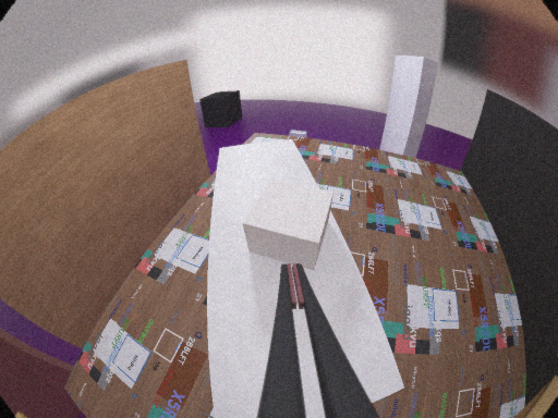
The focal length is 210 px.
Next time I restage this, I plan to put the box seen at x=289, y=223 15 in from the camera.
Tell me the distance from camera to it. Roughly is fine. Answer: 11 in
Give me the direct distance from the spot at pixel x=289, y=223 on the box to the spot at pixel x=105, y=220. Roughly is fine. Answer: 21 in
